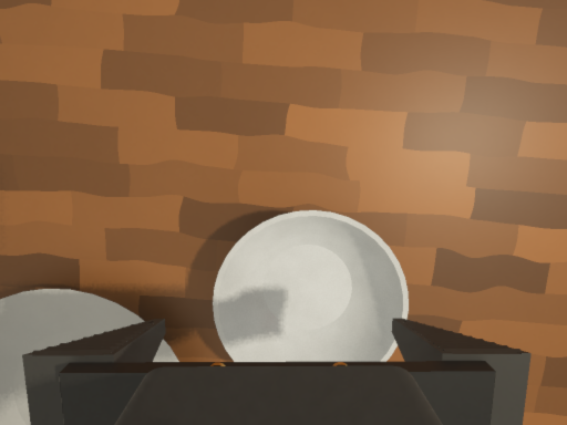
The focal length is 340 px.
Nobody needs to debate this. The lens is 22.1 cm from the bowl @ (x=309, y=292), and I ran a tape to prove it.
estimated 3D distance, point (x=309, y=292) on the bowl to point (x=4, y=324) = 19.6 cm
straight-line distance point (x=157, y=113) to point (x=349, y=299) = 17 cm
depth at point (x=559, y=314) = 22.5 cm
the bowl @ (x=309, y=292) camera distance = 22.1 cm
